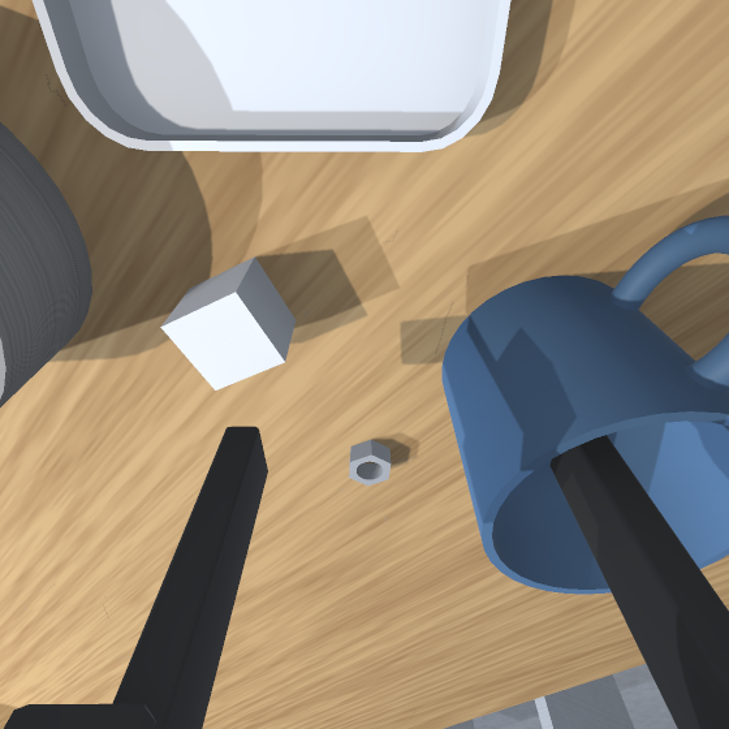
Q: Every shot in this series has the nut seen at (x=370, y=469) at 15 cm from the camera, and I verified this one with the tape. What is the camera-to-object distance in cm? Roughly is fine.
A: 15 cm
